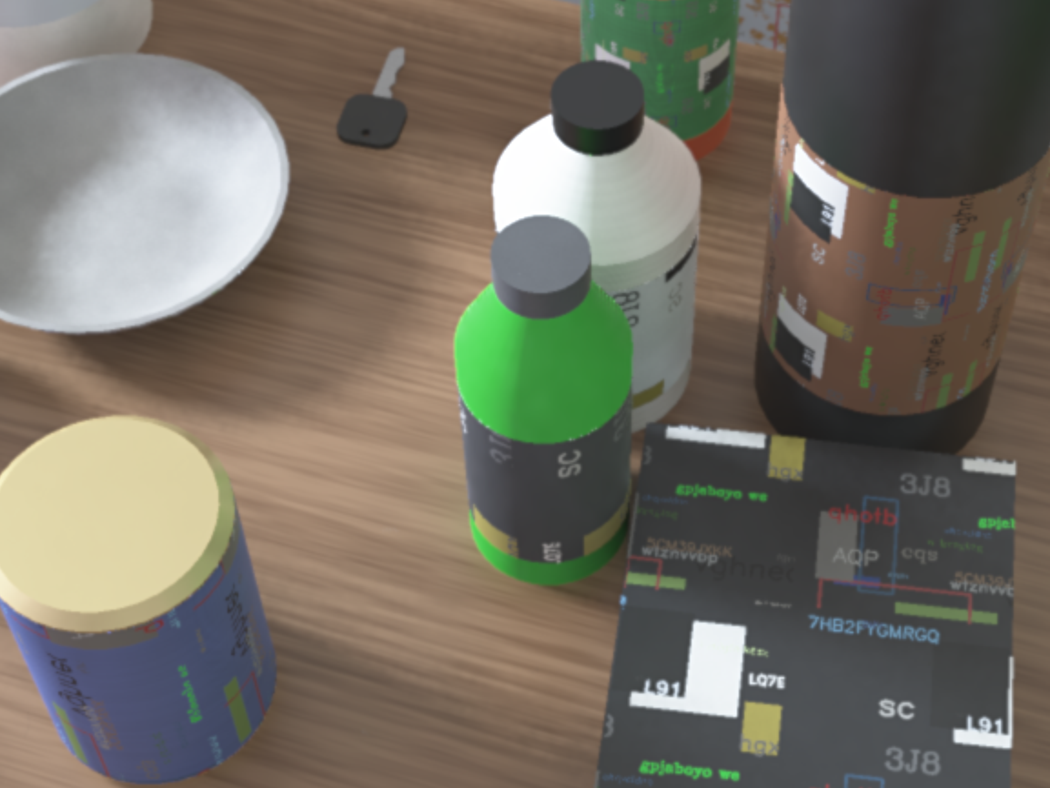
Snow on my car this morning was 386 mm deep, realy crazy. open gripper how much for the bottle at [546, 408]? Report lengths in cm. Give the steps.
Depth ≈ 66.4 cm
Opposite edges: (459, 400), (630, 400)
Size in the image = 630 - 459 = 171 px
Focal length ≈ 2110 px
True size = depth * size in the image / focal length = 66.4 * 171 / 2110 = 5.4 cm
